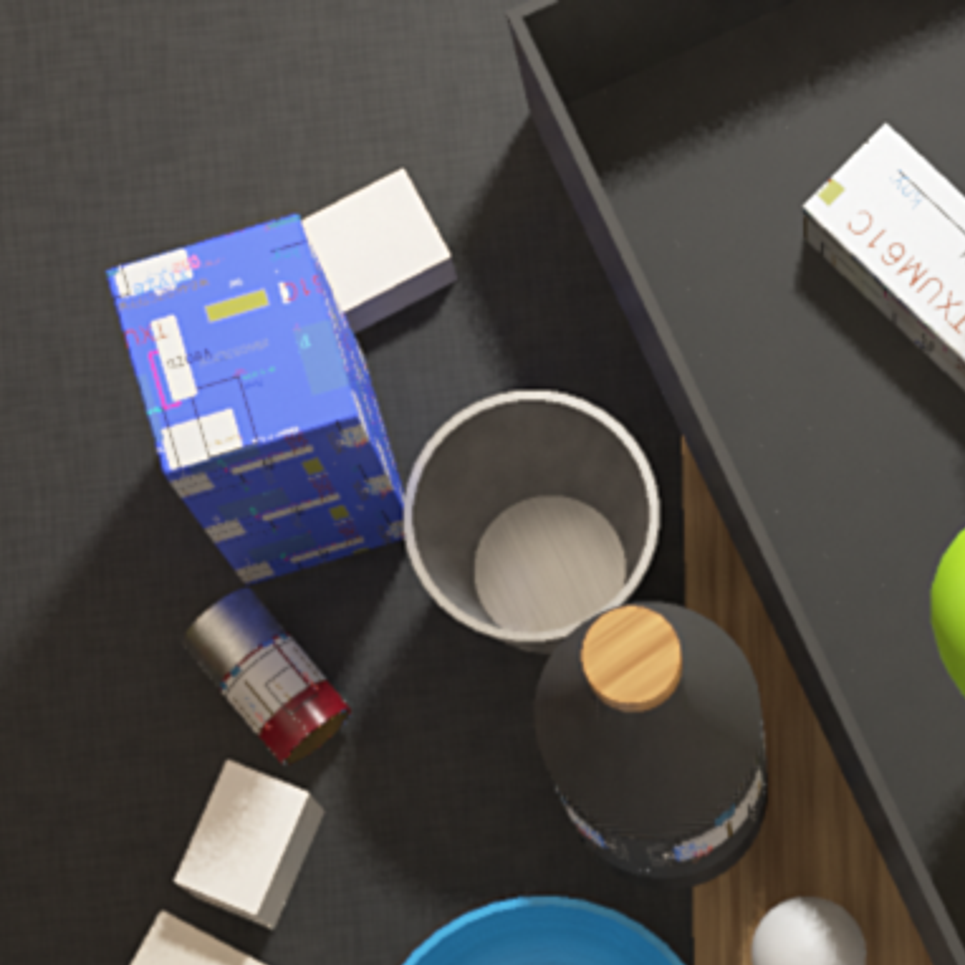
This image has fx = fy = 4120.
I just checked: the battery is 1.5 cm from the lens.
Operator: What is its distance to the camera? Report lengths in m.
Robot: About 1.54 m, going by the photo. Is 1.5 cm a typo?
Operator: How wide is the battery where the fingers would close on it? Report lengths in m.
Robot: approximately 0.03 m
